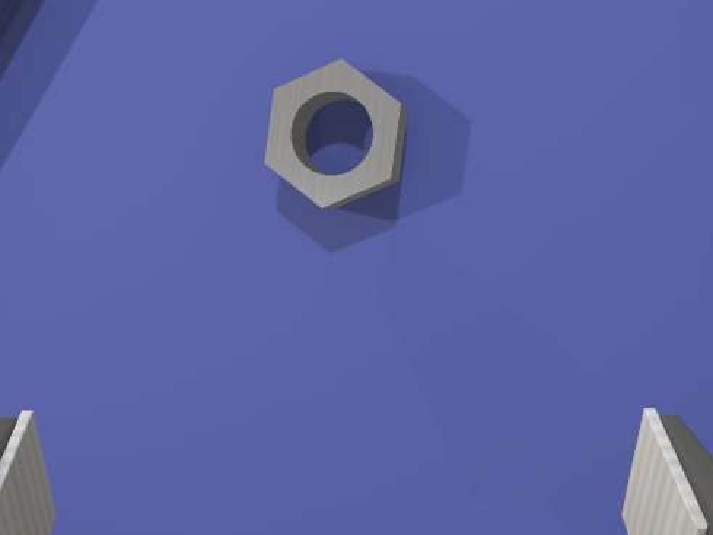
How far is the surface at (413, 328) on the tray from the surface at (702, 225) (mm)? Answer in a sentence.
It's about 61 mm.
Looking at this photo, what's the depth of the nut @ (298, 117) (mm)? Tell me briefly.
188 mm, roughly.
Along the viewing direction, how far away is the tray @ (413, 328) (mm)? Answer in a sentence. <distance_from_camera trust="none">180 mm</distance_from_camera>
I'd estimate 197 mm.
